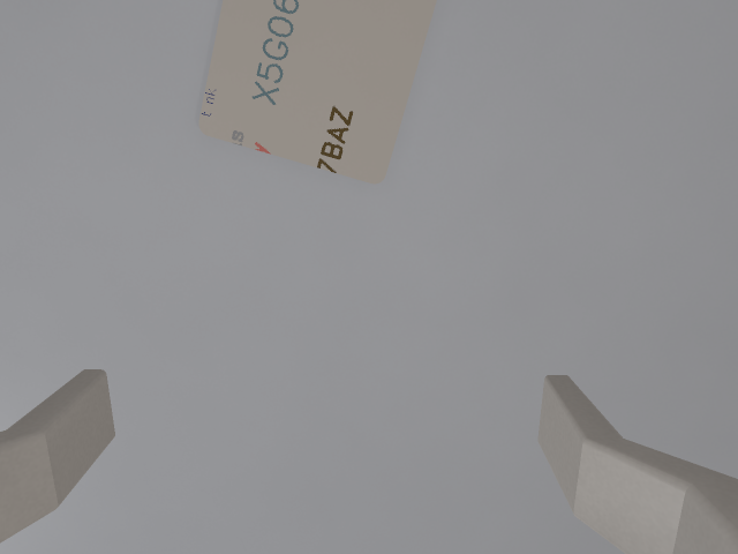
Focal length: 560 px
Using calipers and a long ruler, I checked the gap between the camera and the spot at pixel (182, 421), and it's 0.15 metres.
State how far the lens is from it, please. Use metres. 0.15 metres
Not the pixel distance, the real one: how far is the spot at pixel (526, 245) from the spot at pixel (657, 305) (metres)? 0.04 metres
